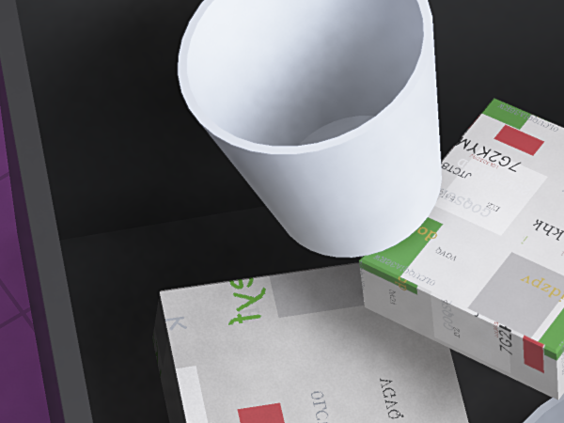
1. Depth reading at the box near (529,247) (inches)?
roughly 36.6 inches
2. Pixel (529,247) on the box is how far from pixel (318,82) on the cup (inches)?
roughly 3.7 inches
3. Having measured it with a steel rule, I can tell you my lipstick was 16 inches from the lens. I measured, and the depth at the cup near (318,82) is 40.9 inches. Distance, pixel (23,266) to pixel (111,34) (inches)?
roughly 5.9 inches
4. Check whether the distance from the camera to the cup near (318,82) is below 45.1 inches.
yes
